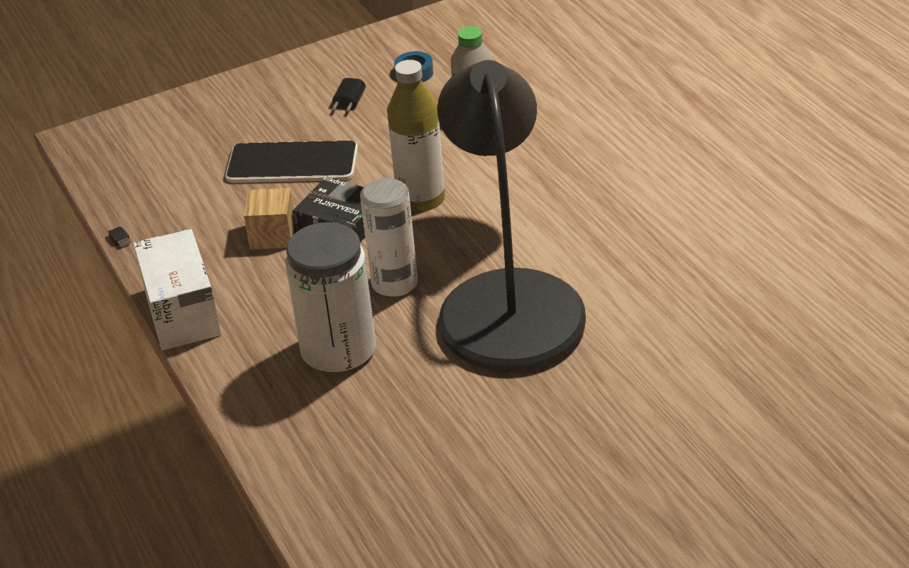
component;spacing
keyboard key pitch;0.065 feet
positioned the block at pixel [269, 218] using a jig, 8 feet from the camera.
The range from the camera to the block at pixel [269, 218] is 8 feet.
